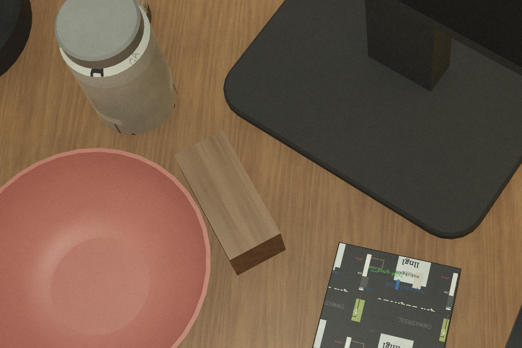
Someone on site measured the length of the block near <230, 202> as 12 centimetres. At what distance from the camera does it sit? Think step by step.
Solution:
Real span = 12.0 cm (as stated)
Edge pixels: (199, 142), (262, 261)
Span in the image = sqrt((262 - 199)^2 + (261 - 142)^2) = 135 px
Focal length: about 1070 px
Distance = focal length * real span / span in the image = 1070 * 12.0 / 135 = 95.1 cm
